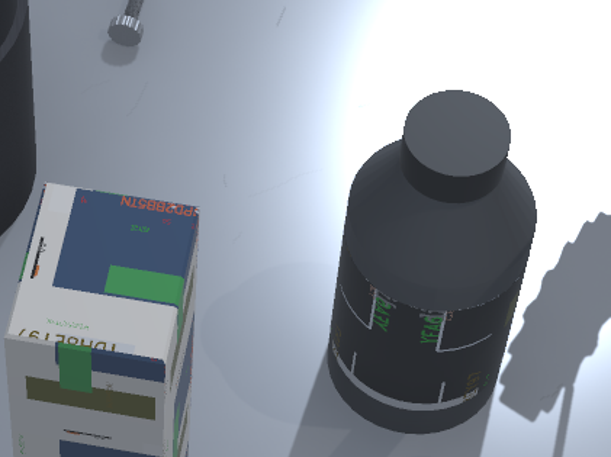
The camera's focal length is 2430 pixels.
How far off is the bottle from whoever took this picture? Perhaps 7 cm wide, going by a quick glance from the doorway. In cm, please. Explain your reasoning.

Physical size: about 5.4 cm
Edge pixels: (342, 243), (523, 279)
Size in pixels = sqrt((523 - 342)^2 + (279 - 243)^2) = 185 px
Distance from the camera = focal length * physical size / size in pixels = 2430 * 5.4 / 185 = 70.9 cm
